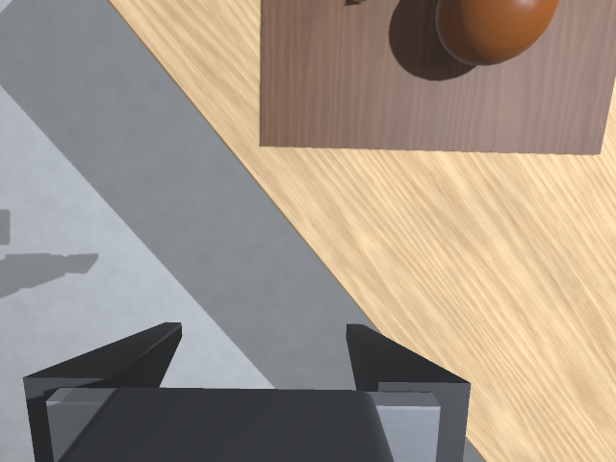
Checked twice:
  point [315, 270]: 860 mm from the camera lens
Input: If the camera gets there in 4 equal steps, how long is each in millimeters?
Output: 215 mm.
